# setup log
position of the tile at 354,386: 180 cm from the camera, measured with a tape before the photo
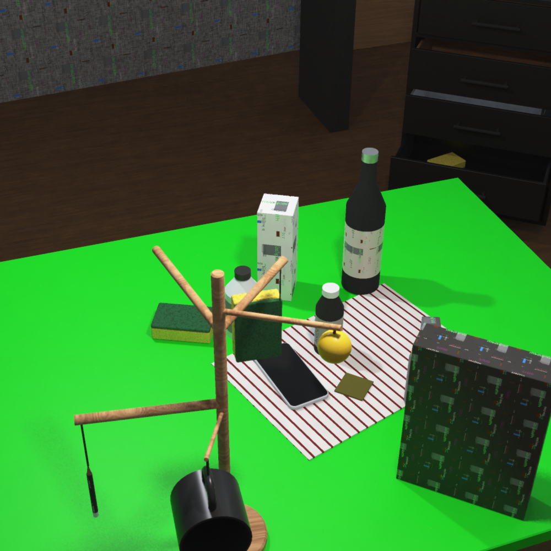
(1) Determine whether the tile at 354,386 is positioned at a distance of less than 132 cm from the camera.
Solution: no
